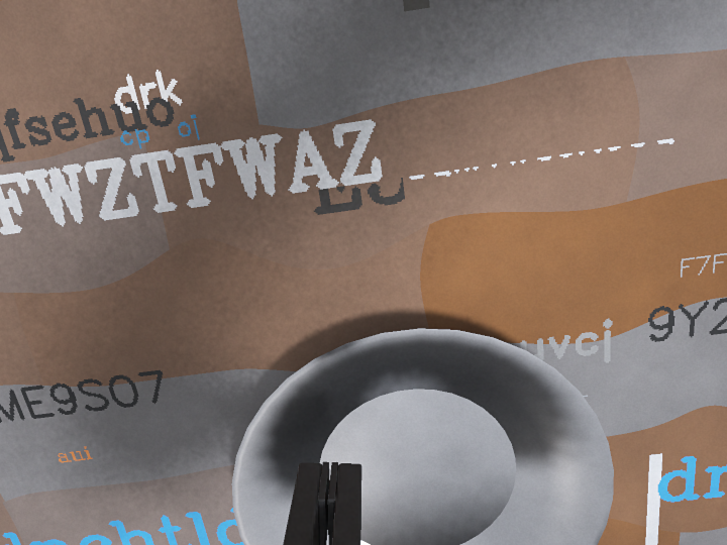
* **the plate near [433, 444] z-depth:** 20 centimetres
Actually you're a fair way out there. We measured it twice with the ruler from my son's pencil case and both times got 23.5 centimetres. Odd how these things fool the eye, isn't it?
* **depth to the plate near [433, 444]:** 23.5 centimetres
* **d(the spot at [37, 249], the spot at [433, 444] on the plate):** 23.2 centimetres
